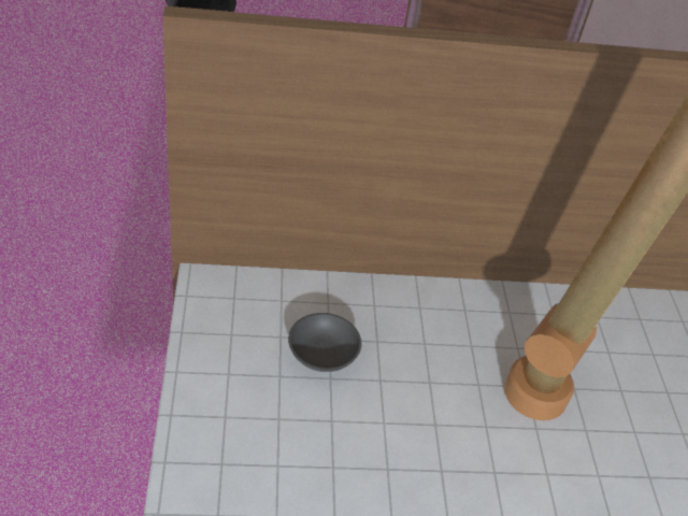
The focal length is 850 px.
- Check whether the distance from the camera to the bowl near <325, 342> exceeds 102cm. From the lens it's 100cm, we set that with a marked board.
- no
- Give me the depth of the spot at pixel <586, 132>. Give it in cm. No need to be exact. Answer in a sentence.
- The spot at pixel <586, 132> is at a depth of 95cm.
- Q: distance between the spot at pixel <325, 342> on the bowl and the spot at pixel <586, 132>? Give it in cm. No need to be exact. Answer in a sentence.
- The segment joining the spot at pixel <325, 342> on the bowl and the spot at pixel <586, 132> has a length of 38cm.
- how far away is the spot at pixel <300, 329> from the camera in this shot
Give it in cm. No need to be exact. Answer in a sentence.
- The camera is separated from the spot at pixel <300, 329> by 100cm.
